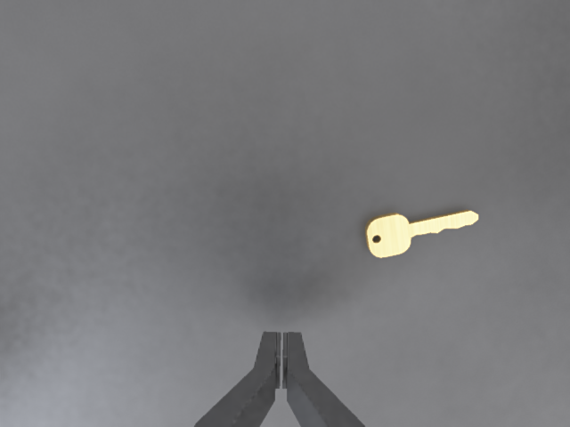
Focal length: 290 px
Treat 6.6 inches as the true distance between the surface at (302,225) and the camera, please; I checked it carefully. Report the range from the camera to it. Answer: 6.6 inches
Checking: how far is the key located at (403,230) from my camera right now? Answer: About 6.5 inches
